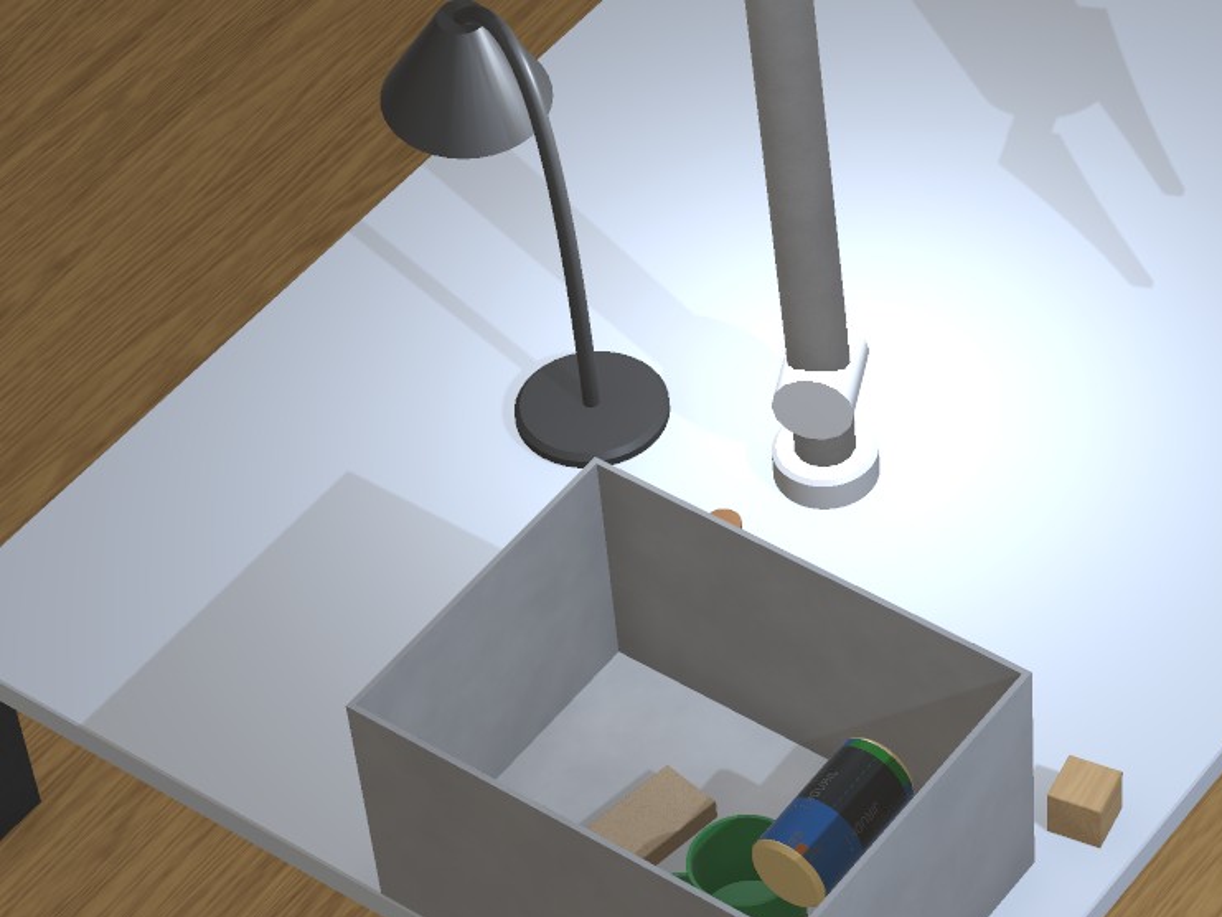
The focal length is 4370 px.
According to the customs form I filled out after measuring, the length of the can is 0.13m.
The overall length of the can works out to 0.13m.
